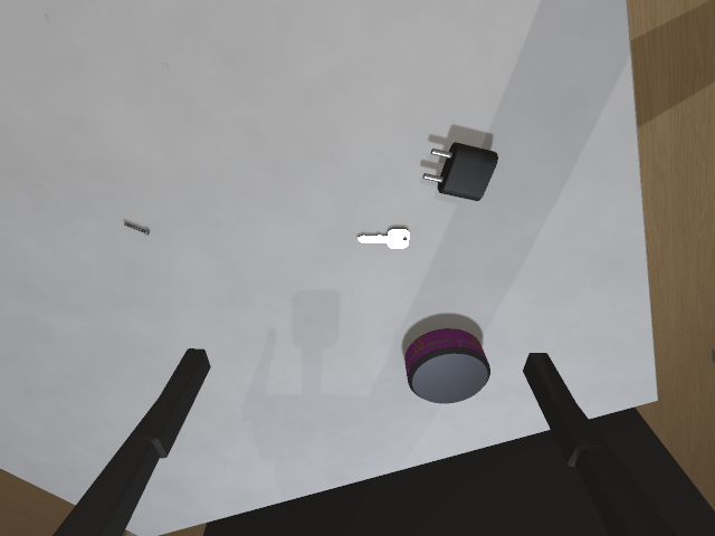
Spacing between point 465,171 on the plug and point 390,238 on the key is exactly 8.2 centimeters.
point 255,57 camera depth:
23 centimeters
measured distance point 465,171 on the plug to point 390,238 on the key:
8.2 centimeters
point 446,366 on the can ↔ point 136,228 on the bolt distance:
30.6 centimeters
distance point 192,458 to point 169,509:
17.3 centimeters
